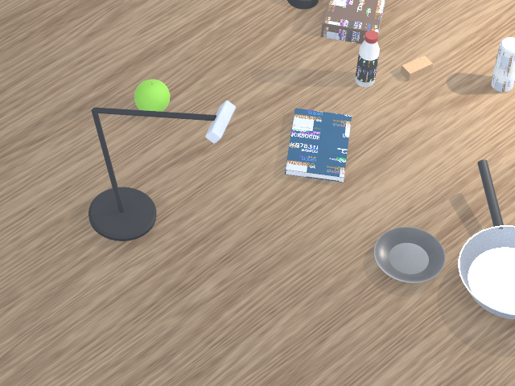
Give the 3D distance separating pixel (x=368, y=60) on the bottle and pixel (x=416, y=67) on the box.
Roughly 0.5 feet.

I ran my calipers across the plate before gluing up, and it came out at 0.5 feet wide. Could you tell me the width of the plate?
0.5 feet.

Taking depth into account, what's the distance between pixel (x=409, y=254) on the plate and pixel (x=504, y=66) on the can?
Roughly 1.9 feet.

